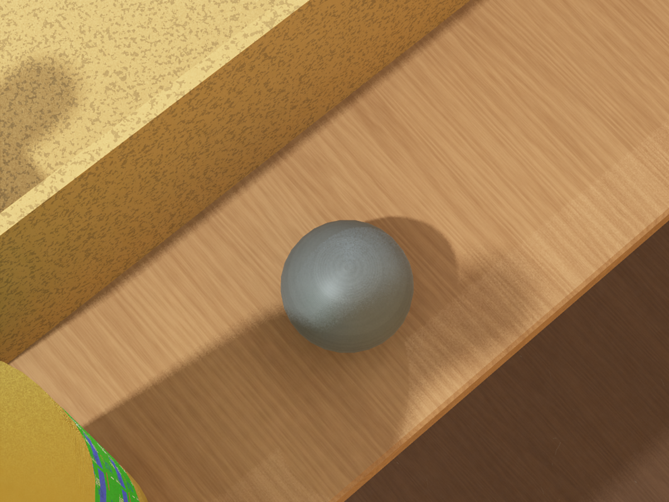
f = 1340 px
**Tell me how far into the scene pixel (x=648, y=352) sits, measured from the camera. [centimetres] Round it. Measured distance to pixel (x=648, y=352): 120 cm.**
120 cm

